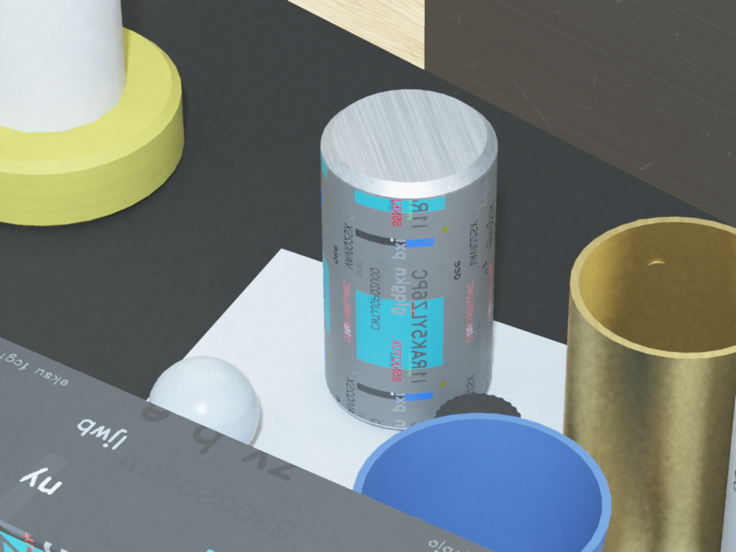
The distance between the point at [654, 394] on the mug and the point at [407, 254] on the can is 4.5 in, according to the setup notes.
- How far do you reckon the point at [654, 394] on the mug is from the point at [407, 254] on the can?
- 4.5 in
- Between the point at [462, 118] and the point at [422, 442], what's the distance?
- 6.1 in
